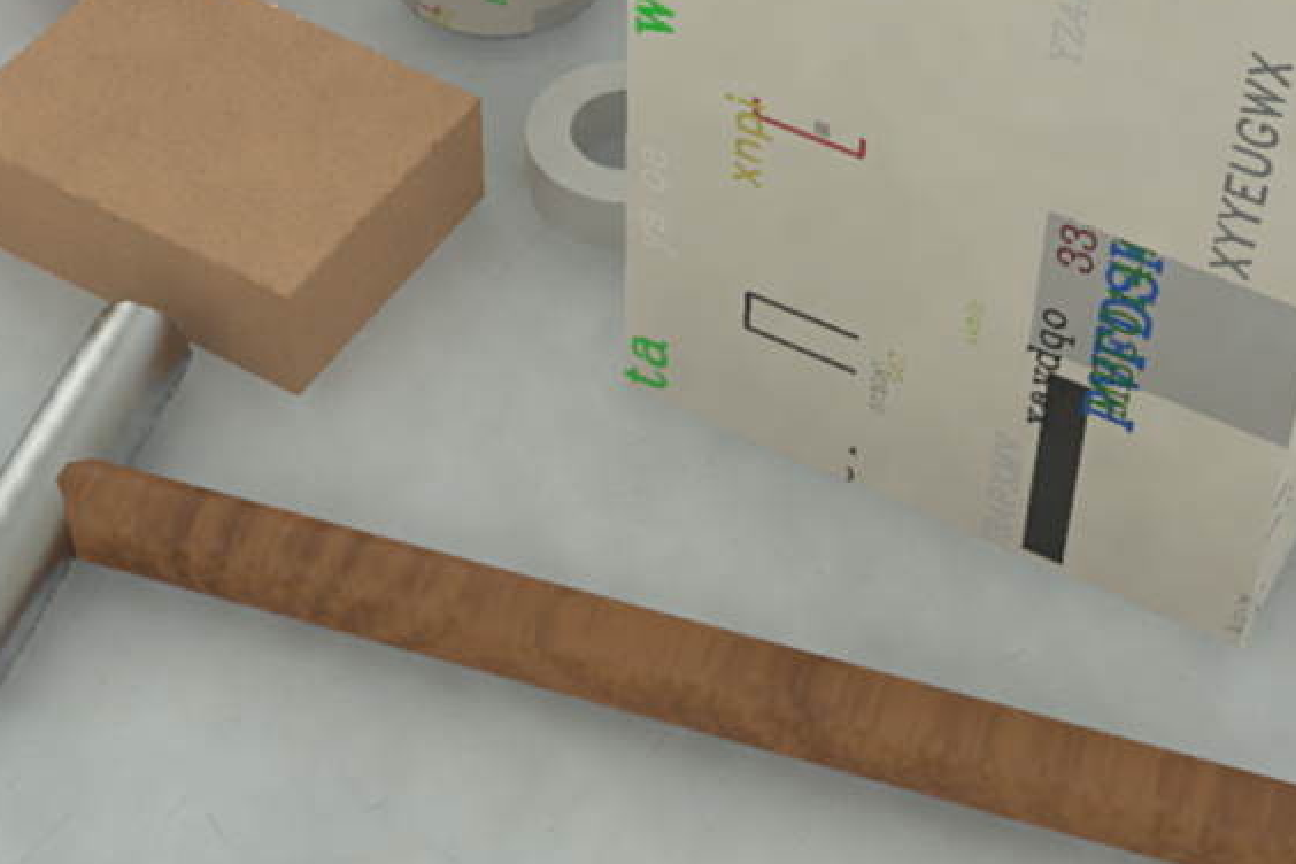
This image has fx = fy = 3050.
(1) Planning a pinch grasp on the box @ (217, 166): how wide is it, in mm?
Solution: 124
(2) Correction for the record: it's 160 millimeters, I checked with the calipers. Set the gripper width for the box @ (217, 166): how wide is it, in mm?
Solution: 160
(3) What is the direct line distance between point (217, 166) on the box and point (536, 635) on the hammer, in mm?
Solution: 212
